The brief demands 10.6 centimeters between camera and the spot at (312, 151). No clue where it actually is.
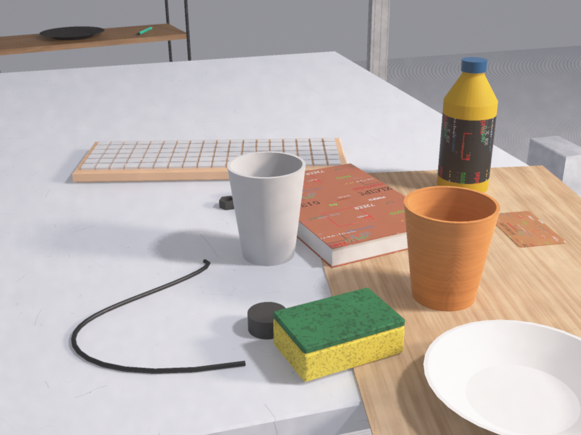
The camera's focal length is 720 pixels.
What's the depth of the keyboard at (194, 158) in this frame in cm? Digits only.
96.4

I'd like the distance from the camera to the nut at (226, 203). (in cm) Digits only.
84.8

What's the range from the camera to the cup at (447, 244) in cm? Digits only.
60.1

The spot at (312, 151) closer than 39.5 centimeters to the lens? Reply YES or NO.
NO

